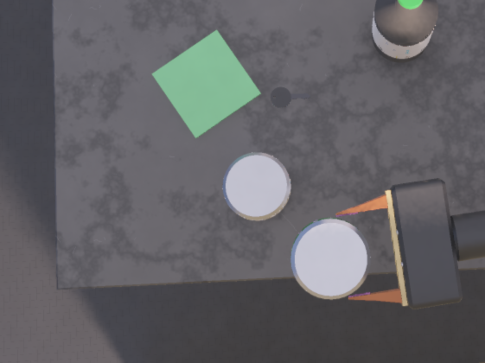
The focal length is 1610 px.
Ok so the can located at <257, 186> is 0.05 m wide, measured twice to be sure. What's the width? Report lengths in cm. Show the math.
Physical span = 5.0 cm (as stated)
No estimate is needed, so the answer is 5.0 cm.
